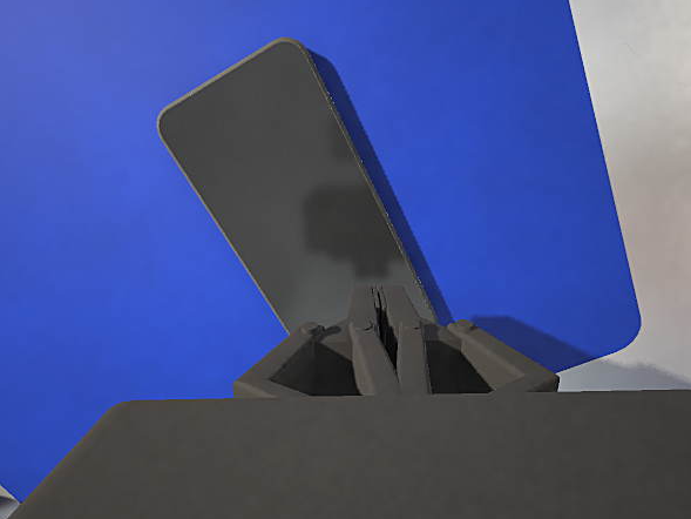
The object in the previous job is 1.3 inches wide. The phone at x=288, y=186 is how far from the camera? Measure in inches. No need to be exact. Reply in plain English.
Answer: The distance between the lens and the phone at x=288, y=186 is 6 inches.
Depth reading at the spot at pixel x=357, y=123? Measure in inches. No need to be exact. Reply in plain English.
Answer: Relative to the camera, the spot at pixel x=357, y=123 sits at a depth of 6 inches.
